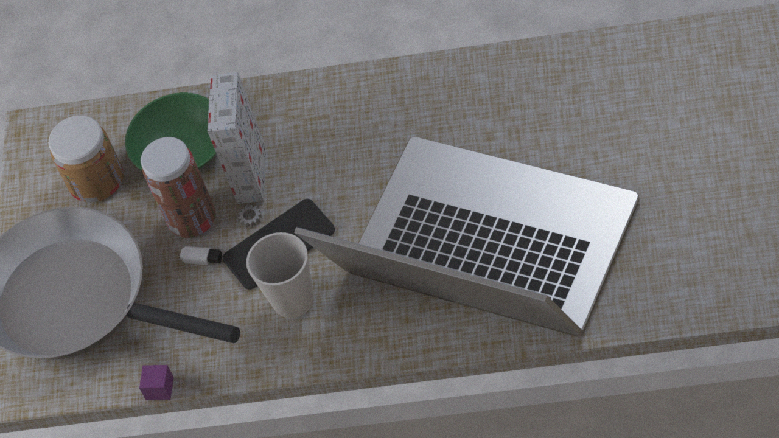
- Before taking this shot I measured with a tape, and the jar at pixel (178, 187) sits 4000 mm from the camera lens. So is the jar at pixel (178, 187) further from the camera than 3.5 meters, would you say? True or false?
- True
